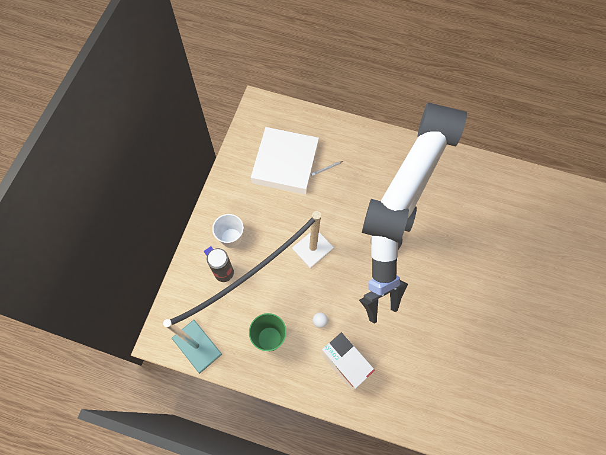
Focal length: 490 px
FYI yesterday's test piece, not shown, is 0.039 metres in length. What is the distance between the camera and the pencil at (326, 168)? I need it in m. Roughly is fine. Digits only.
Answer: 1.4
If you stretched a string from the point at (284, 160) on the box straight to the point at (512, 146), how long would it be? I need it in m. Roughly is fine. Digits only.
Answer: 1.4
